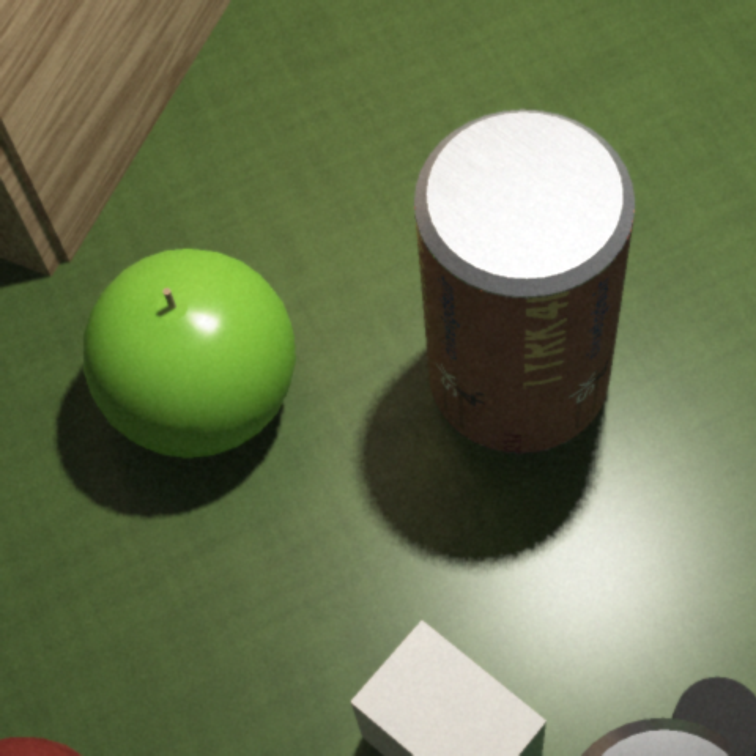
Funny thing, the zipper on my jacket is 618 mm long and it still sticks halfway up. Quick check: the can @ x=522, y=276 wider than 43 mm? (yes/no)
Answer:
Yes
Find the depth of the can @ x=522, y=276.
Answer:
452 mm
